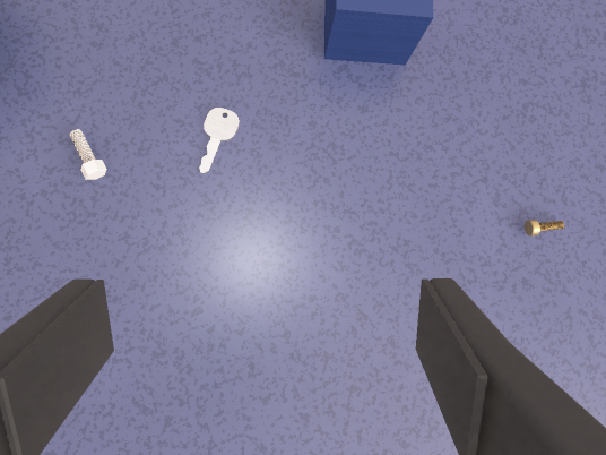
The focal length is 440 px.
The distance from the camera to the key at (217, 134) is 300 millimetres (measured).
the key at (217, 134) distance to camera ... 300 millimetres
